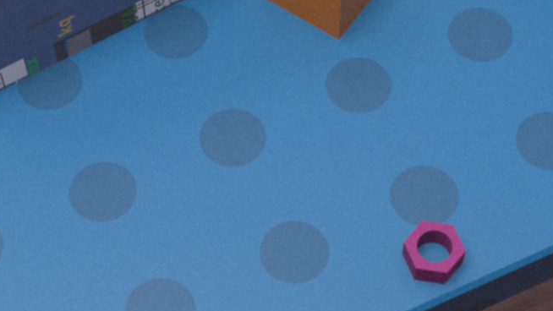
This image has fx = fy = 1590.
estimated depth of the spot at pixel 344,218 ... 58.7cm
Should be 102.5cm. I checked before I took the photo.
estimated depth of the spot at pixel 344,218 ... 102.5cm
